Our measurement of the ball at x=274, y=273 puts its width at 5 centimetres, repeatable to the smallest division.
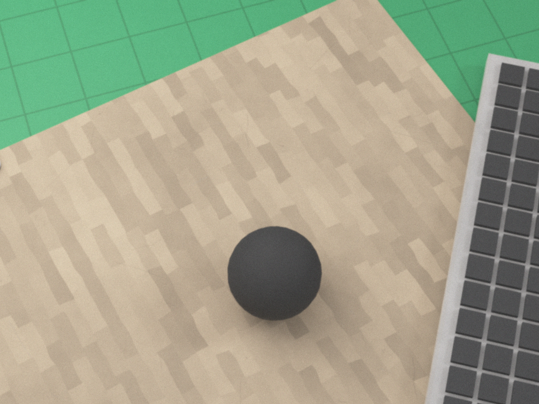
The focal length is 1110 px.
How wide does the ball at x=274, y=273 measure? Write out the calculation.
True span = 5.0 cm (from the question)
So the width is 5.0 cm.
